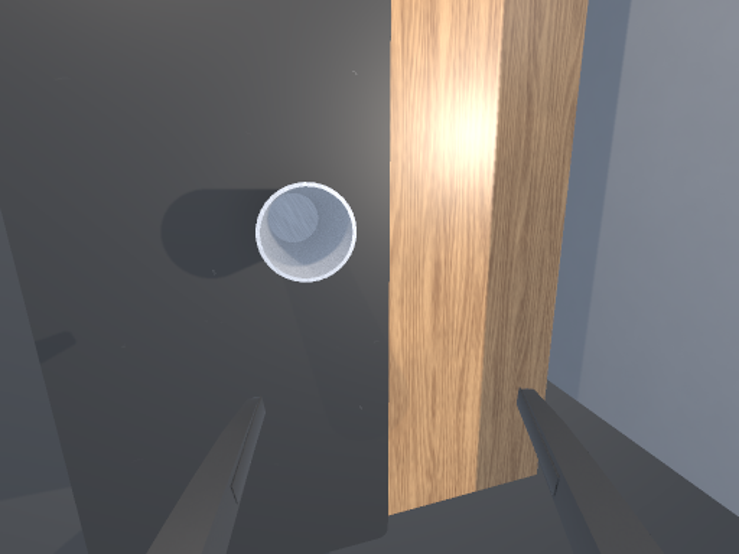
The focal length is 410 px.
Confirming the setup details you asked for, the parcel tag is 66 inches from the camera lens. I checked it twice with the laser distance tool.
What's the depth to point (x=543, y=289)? About 19.5 inches
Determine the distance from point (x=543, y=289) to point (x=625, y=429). About 14 inches
